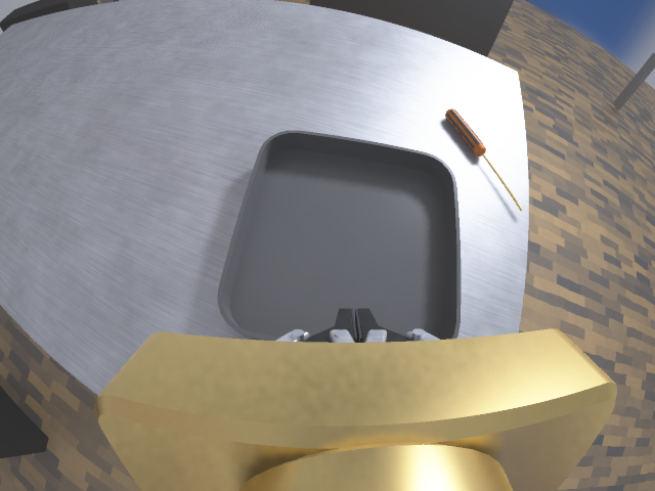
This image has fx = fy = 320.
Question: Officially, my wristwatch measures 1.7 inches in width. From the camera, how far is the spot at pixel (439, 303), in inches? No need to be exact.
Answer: roughly 10 inches

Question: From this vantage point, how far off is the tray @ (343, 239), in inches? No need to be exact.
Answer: roughly 11 inches

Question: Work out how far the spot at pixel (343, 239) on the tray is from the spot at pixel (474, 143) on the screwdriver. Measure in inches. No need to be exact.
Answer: roughly 8 inches

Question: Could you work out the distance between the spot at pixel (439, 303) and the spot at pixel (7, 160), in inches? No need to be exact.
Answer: roughly 25 inches

